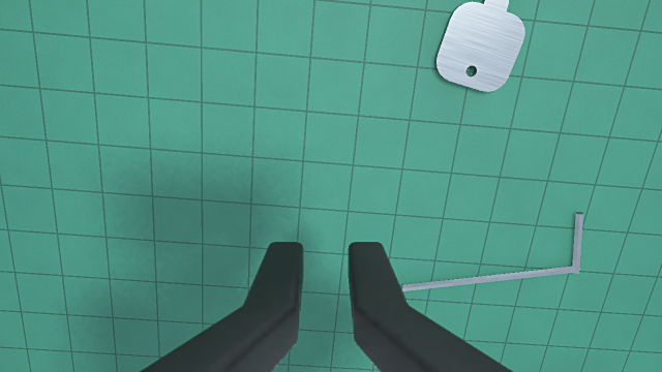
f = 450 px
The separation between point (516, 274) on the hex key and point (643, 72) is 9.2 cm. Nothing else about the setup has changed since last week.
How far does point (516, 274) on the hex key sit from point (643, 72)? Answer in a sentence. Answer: Point (516, 274) on the hex key and point (643, 72) are 9.2 cm apart.
